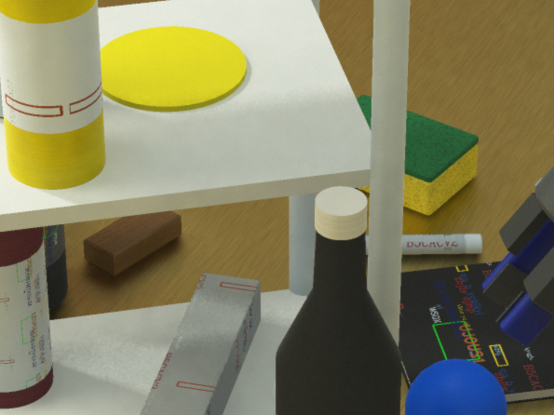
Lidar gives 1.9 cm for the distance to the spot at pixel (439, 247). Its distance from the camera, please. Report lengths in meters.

I think there's been a mix-up: it looks like 1.9 m, not 1.9 cm.

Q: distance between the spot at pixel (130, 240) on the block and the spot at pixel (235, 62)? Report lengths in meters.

About 0.3 m.

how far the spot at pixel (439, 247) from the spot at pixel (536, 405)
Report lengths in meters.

About 0.2 m.

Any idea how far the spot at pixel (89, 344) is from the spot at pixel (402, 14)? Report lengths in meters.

About 0.5 m.

